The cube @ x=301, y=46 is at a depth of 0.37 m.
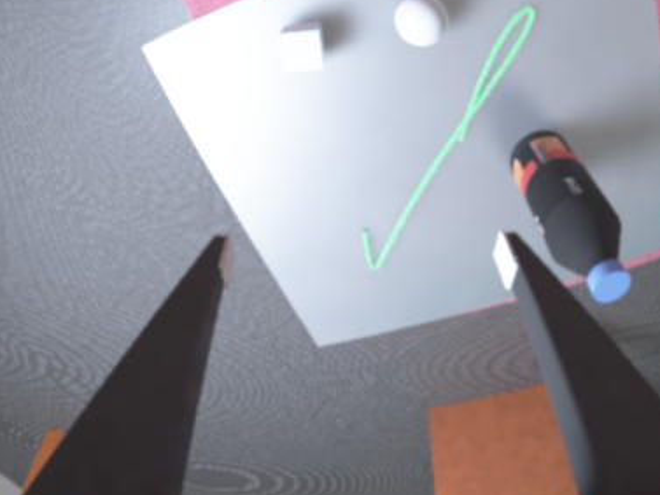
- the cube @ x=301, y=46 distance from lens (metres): 0.37
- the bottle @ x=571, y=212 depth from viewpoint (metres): 0.344
